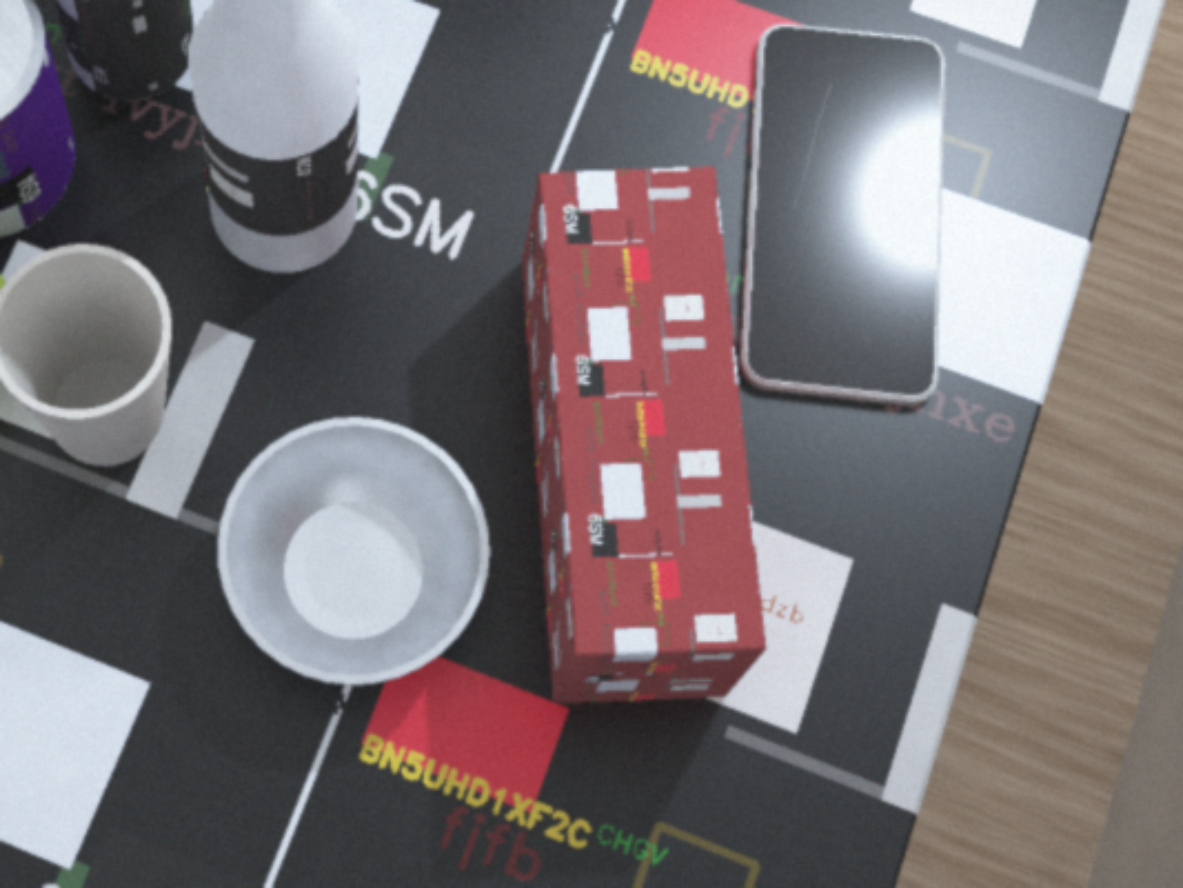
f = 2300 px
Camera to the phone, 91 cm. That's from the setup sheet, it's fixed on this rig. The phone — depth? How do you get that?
Depth ≈ 91.0 cm (your figure)
Answer: 91.0 cm
